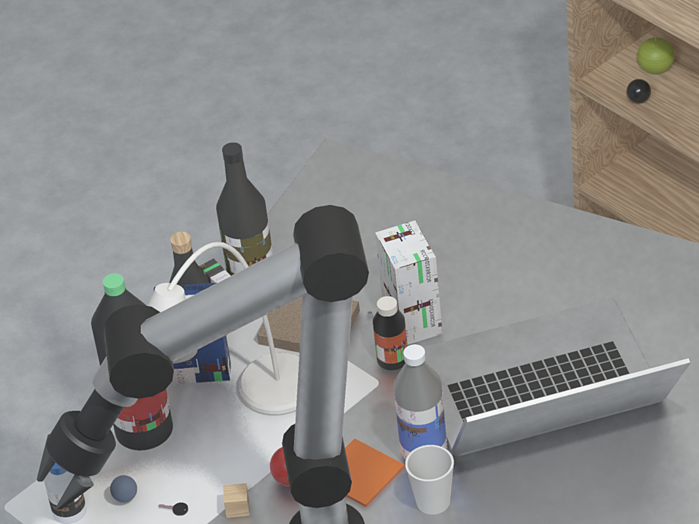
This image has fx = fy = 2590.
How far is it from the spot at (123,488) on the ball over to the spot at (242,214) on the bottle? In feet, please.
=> approx. 1.5 ft
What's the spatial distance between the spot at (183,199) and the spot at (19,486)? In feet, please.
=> approx. 2.8 ft
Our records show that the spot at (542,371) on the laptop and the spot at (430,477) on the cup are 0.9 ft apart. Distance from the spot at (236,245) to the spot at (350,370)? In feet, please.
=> approx. 0.9 ft
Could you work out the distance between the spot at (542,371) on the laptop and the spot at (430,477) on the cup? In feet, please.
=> 0.9 ft
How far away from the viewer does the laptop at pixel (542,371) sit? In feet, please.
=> approx. 12.9 ft
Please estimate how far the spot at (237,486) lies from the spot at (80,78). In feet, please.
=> approx. 7.6 ft
